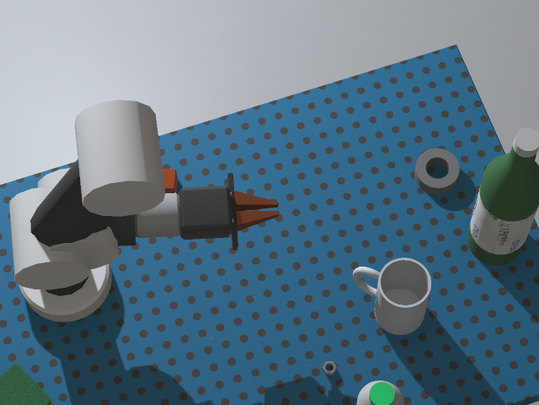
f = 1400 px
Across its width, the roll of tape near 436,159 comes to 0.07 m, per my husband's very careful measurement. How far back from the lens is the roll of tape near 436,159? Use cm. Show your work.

True size = 7.0 cm (from the question)
Edge pixels: (415, 166), (458, 175)
Size in the image = √((458 − 415)² + (175 − 166)²) = 44 px
Distance = focal length × true size / size in the image = 1400 × 7.0 / 44 = 222.7 cm
